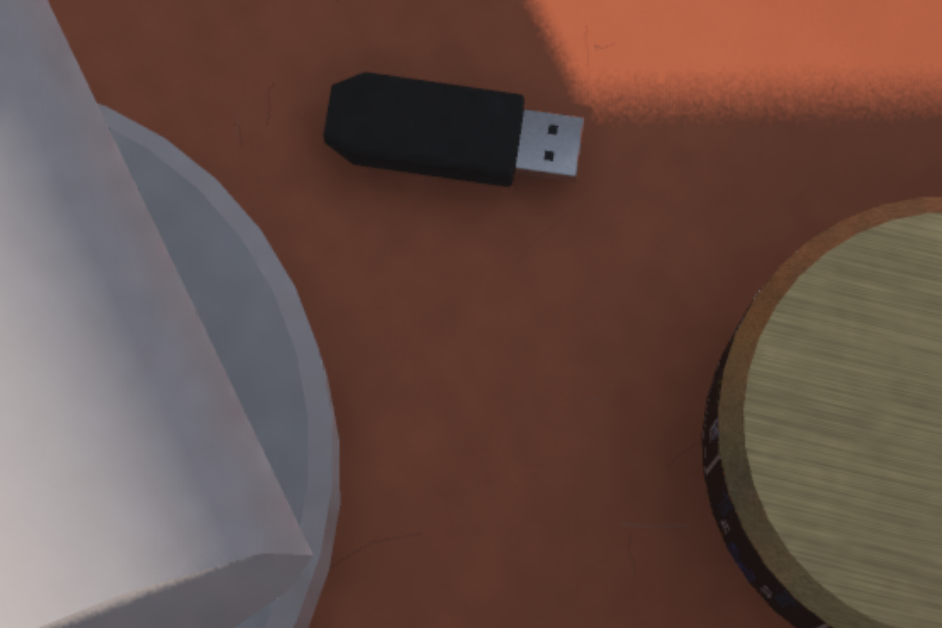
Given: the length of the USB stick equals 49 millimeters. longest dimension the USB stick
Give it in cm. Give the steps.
True size = 4.9 cm (your figure)
No estimate is needed, so the answer is 4.9 cm.
